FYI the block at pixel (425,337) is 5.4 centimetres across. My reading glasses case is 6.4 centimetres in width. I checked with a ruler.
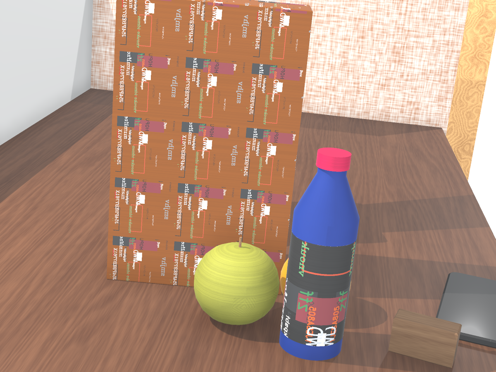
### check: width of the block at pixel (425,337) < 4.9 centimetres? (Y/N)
N

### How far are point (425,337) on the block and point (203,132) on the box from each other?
~38.2 centimetres

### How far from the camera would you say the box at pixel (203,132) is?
~104.6 centimetres

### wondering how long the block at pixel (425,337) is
~7.9 centimetres

